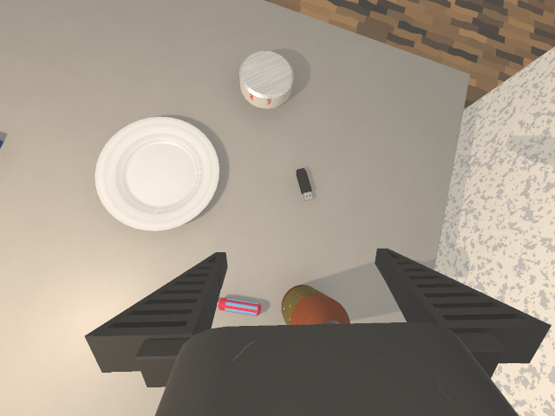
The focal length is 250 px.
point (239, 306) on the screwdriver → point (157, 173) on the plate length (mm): 227
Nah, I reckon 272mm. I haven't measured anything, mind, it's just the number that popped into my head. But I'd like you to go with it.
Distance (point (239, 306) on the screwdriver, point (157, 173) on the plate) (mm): 227
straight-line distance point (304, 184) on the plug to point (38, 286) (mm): 392
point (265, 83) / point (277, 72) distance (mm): 27
